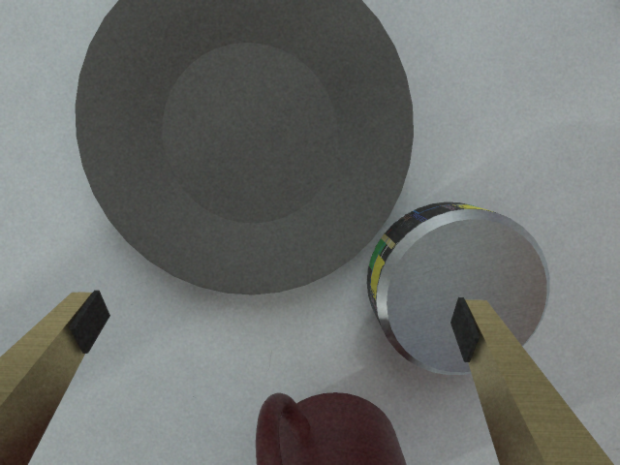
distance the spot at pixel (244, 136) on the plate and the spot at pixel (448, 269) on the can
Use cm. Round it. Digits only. 12
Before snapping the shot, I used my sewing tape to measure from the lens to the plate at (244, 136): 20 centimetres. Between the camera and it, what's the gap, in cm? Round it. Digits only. 20
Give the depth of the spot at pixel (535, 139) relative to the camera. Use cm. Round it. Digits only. 21
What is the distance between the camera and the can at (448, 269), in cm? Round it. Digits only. 18
